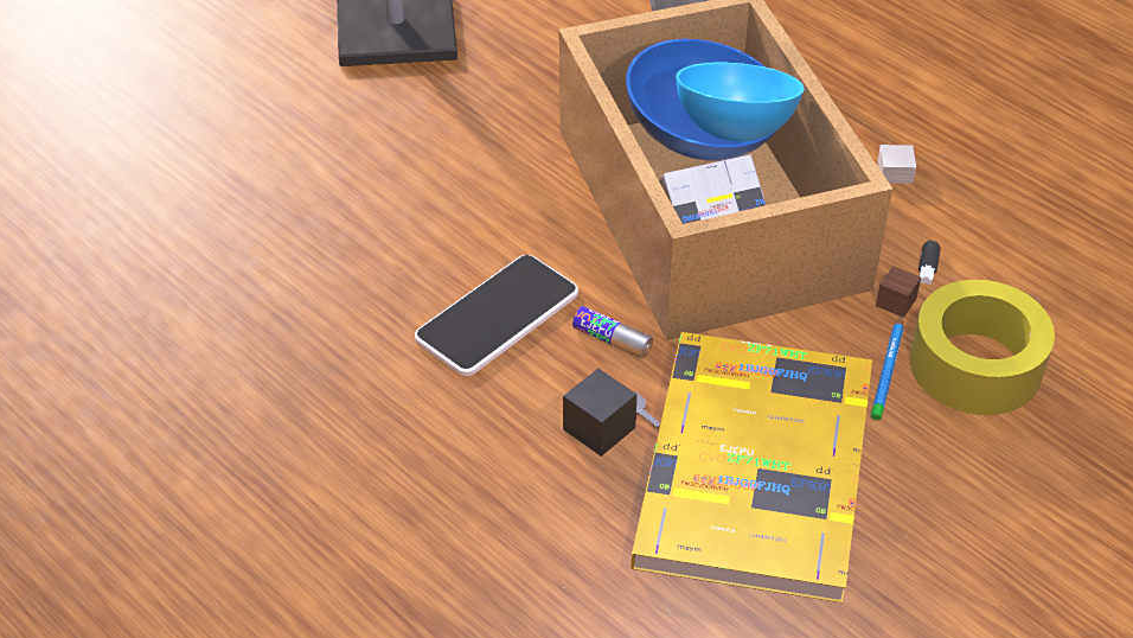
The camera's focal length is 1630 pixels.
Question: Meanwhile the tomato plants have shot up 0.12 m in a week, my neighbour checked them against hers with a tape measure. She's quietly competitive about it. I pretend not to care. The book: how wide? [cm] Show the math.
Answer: Distance from the camera ≈ 131.2 cm
Edges: (655, 449), (857, 481)
Span in pixels = √((857 − 655)² + (481 − 449)²) = 205 px
Real span = distance from the camera × span in pixels / focal length = 131.2 × 205 / 1630 = 16.5 cm
